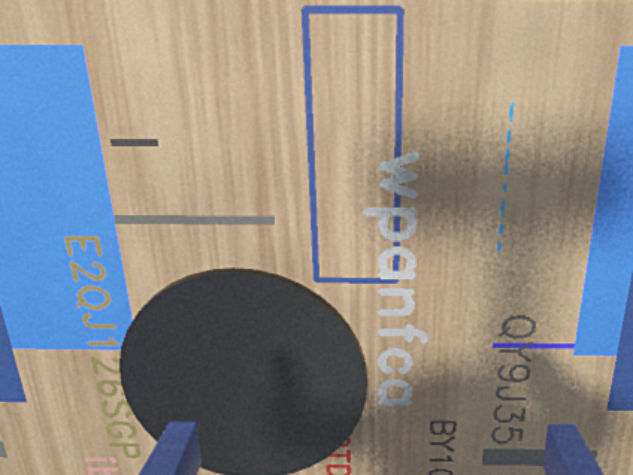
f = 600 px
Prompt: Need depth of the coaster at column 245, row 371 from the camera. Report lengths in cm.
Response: Around 22.3 cm.

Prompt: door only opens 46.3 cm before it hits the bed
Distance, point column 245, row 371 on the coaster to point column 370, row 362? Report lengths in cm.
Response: Around 4.6 cm.

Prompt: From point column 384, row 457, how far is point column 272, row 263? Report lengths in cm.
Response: Around 9.4 cm.

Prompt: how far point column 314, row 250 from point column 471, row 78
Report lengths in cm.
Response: Around 7.6 cm.

